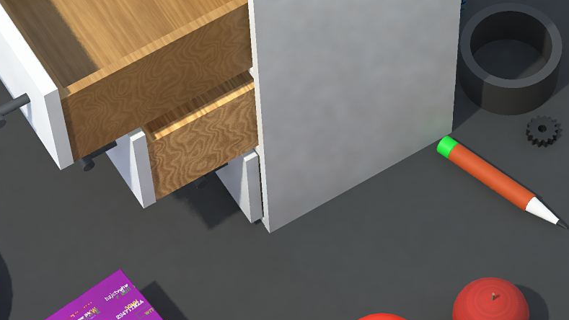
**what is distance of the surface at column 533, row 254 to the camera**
2.03 meters

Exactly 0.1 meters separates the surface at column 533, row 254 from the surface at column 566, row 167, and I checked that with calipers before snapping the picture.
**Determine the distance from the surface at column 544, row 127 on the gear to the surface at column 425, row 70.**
0.18 meters

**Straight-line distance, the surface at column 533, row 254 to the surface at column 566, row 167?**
0.1 meters

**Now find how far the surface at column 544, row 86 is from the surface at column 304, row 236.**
0.27 meters

